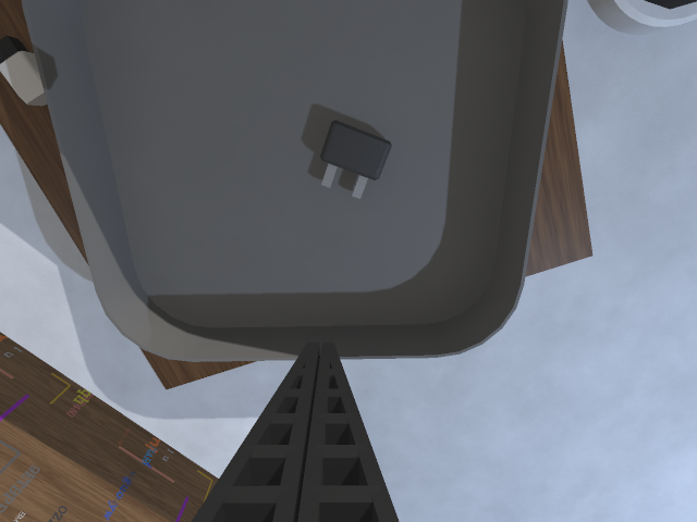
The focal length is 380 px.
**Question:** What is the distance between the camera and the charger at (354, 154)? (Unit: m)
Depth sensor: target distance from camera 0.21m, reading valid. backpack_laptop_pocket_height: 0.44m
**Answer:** 0.21

